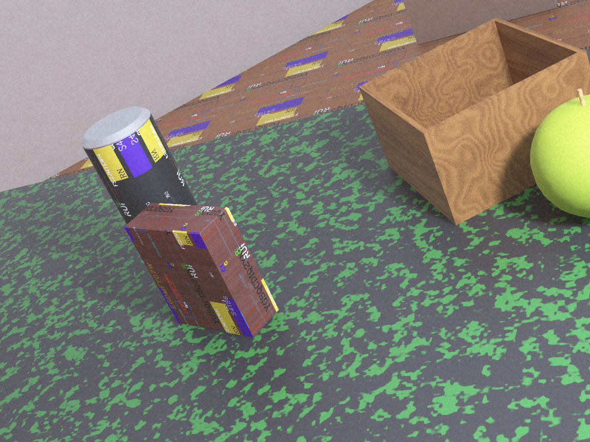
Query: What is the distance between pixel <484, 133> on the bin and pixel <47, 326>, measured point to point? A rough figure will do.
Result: 37 cm
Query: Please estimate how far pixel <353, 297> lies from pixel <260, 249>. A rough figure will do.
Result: 12 cm
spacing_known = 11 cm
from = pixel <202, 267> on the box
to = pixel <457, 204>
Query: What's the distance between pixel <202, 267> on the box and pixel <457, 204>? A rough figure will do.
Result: 11 cm
